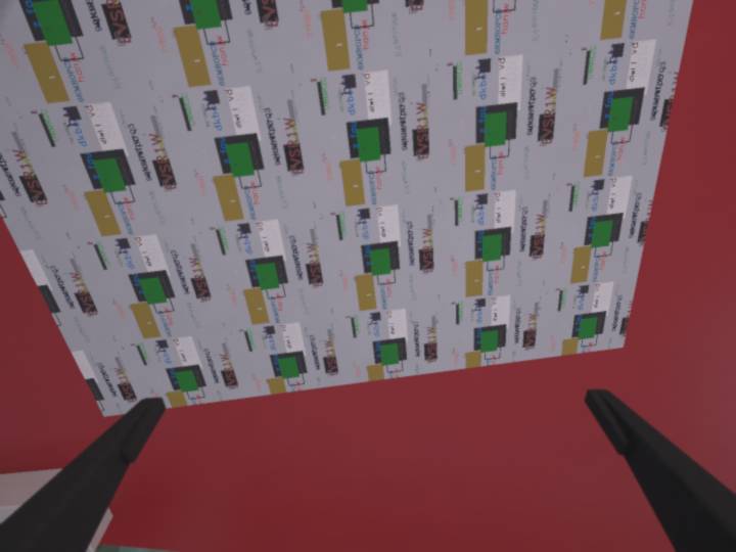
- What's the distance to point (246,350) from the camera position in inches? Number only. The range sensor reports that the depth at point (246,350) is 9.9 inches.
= 9.9
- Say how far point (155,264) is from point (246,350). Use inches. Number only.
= 2.9
